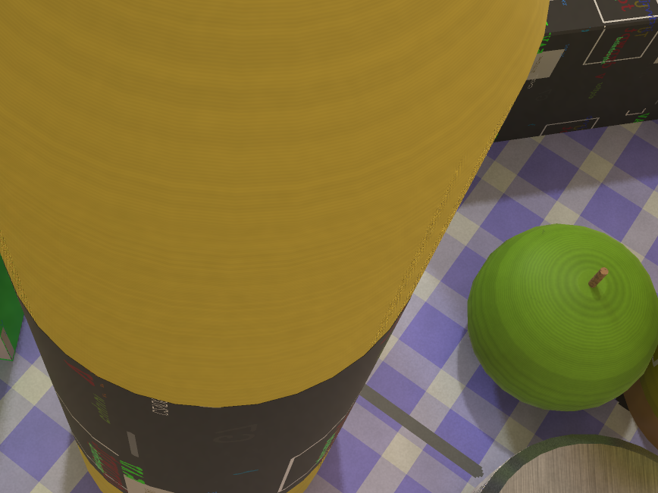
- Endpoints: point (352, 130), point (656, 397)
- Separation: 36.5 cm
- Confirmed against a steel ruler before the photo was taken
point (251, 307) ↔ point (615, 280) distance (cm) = 28.5
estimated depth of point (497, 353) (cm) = 45.9
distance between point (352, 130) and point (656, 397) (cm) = 36.5
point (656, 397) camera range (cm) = 48.2
